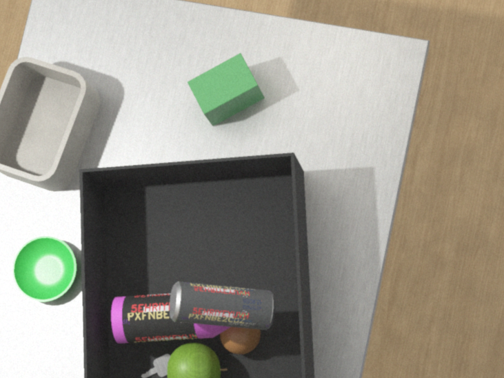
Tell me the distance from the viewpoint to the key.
Roughly 6 ft from the viewpoint.

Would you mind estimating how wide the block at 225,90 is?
0.3 ft

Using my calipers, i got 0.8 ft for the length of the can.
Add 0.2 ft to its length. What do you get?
That comes to 1 ft.

